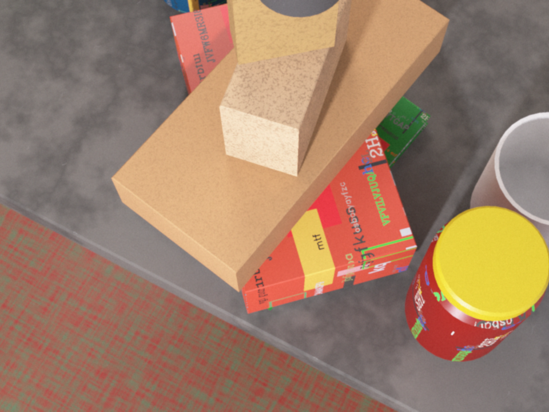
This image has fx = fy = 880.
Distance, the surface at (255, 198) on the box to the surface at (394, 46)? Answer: 15.2 cm
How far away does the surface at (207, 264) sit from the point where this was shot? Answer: 60.3 cm
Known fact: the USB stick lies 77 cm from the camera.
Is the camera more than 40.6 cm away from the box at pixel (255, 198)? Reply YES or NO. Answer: YES
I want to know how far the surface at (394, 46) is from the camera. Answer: 62.4 cm
